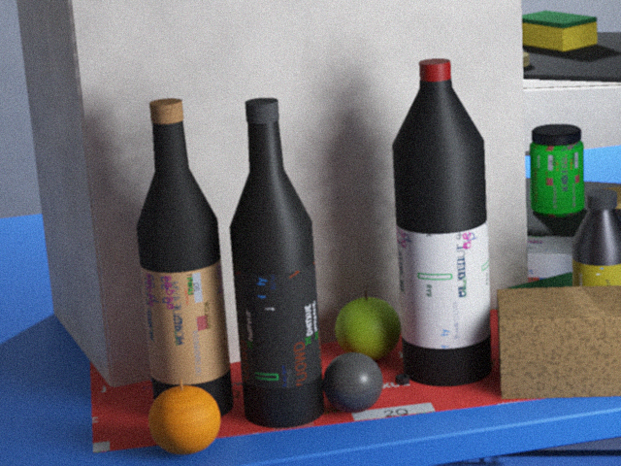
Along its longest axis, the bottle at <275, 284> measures 0.3 m.
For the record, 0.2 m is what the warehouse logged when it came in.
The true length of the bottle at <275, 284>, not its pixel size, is 0.2 m.
